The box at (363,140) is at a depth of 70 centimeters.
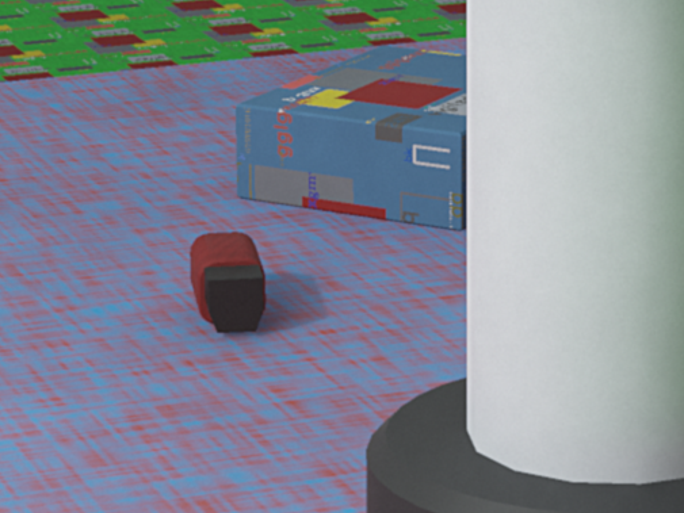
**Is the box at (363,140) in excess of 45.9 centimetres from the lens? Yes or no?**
Yes.

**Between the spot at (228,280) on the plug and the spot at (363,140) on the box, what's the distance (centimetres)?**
8.6 centimetres.

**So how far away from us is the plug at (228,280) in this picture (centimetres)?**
62.3 centimetres.

